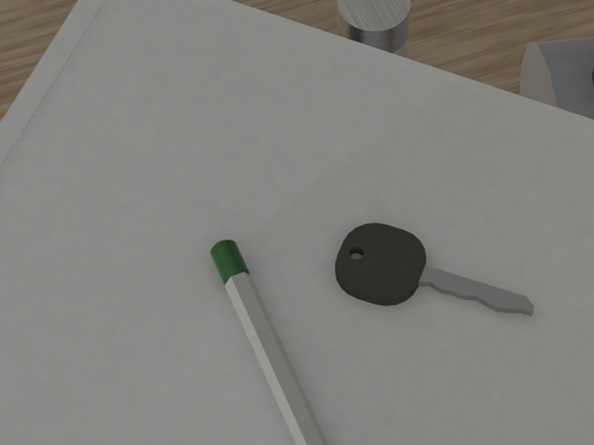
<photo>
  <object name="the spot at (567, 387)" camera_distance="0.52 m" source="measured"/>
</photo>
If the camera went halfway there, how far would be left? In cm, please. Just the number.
26
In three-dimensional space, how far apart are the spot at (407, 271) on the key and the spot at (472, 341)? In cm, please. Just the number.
2.7
